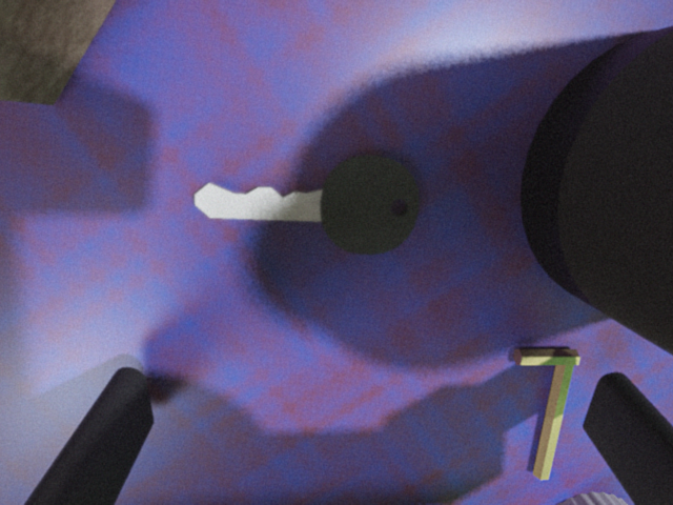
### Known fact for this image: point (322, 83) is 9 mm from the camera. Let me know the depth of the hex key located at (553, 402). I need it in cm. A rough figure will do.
around 11 centimeters

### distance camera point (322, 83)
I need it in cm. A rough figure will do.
9 mm can't be right. It looks like about 9 centimeters.

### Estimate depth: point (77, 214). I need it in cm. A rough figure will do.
around 9 centimeters

